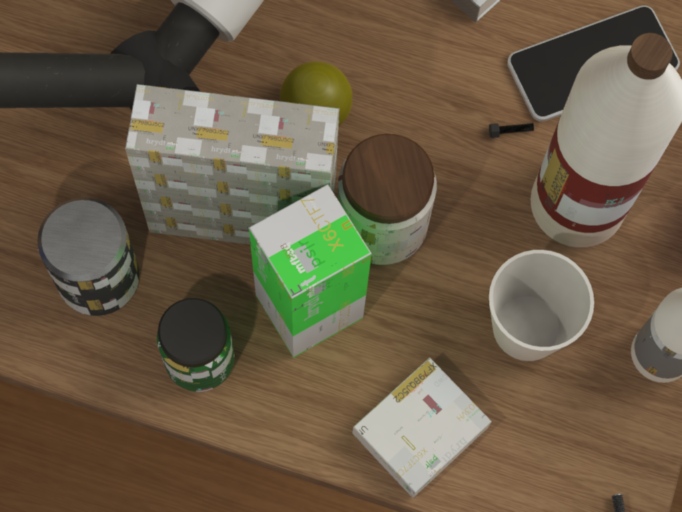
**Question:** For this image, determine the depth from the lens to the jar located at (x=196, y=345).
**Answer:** Roughly 1241 millimetres

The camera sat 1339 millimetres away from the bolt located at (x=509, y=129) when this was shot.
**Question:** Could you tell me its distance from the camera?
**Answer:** 1339 millimetres

